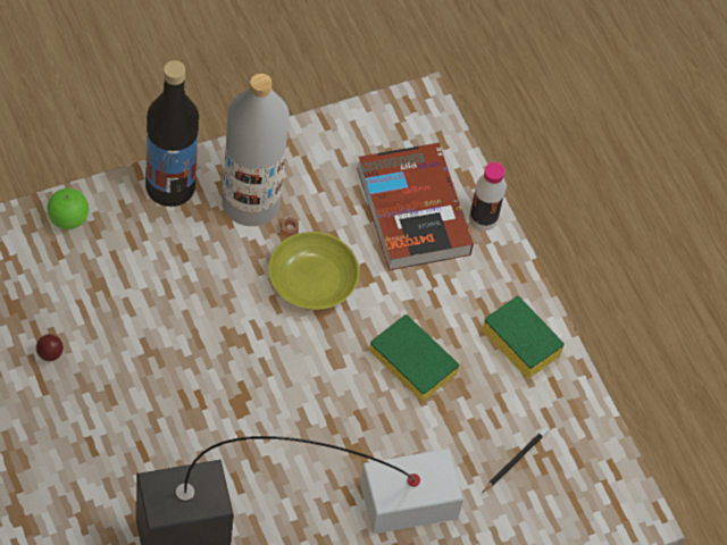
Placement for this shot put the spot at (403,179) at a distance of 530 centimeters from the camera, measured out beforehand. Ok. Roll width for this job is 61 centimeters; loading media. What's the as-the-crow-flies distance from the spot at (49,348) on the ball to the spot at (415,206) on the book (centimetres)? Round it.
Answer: 82 centimeters
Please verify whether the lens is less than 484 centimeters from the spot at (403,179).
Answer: No
